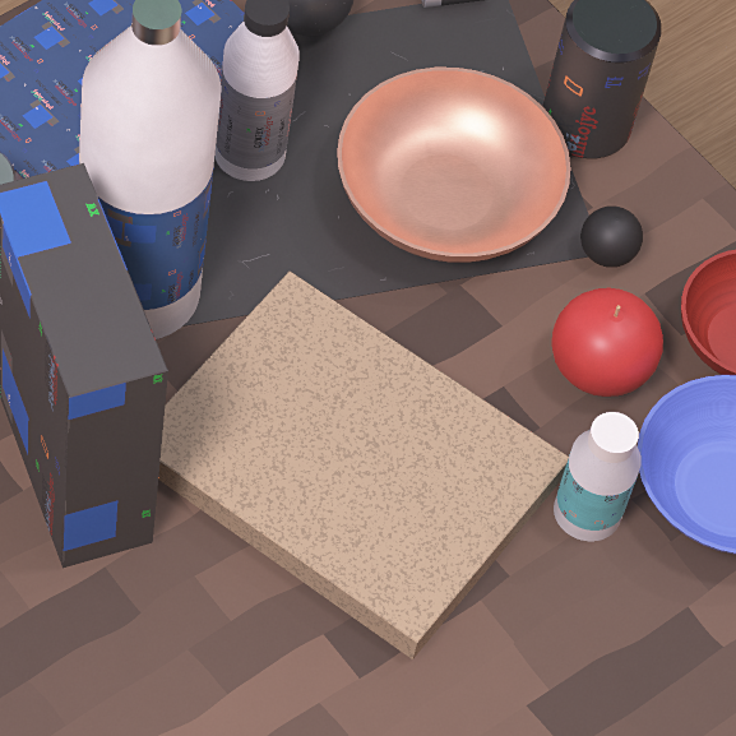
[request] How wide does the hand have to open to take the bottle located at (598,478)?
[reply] approximately 0.04m
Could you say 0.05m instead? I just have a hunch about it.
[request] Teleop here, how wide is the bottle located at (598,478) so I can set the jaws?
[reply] approximately 0.04m
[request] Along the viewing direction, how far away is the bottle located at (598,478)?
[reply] approximately 1.89m
